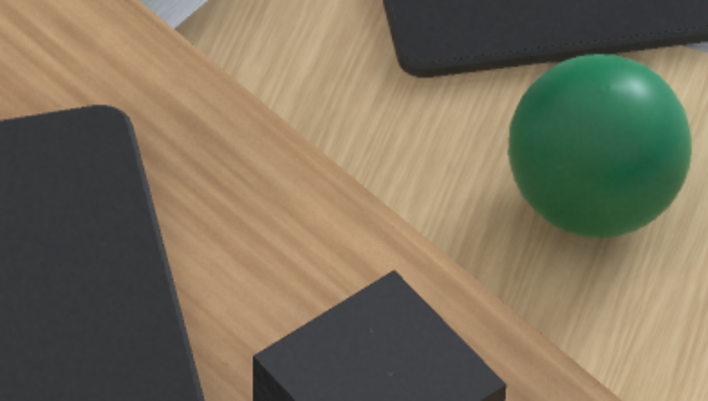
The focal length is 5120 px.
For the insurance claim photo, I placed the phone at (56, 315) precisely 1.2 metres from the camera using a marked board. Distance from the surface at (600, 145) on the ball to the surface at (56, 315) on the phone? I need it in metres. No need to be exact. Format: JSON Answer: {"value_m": 0.3}
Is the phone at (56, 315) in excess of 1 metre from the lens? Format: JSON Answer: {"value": true}
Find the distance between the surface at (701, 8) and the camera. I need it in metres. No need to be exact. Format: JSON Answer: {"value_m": 1.6}
